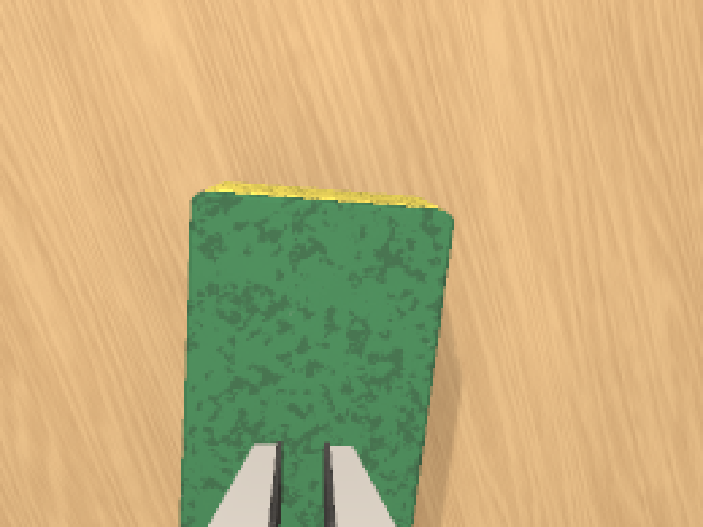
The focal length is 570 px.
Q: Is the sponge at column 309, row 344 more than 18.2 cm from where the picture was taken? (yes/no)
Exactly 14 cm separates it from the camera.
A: No
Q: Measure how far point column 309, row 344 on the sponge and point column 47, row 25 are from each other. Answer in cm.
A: It comes to 11.9 cm.
